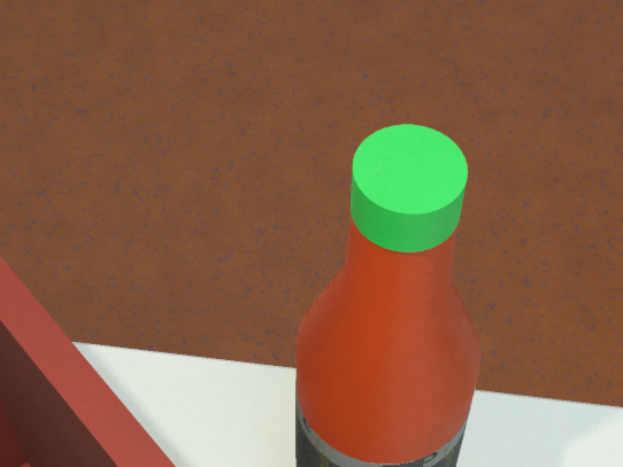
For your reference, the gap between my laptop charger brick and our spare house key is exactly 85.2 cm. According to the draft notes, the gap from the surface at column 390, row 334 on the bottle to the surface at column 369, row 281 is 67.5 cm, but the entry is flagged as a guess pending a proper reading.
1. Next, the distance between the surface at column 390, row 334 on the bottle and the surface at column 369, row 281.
Close to 2.2 cm.
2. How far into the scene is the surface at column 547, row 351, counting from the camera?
That's 158.2 cm.
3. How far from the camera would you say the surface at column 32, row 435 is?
Roughly 44.5 cm.
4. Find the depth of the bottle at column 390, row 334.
About 35 cm from the camera.
